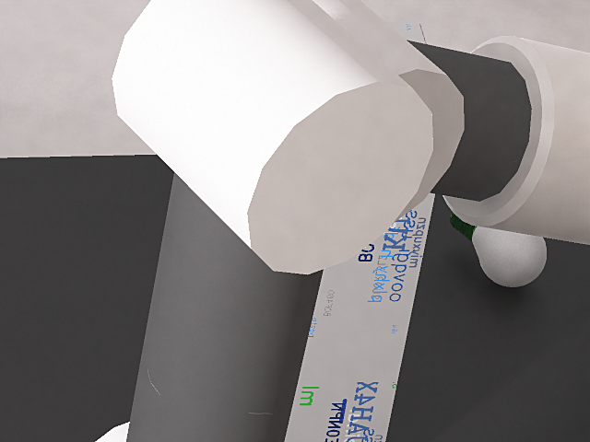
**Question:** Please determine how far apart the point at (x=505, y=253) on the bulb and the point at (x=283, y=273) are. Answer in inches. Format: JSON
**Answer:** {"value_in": 18.7}

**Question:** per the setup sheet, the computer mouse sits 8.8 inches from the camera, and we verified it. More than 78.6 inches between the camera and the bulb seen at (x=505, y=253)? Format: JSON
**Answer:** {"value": false}

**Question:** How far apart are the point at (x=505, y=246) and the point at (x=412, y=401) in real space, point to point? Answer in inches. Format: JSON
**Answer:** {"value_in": 4}

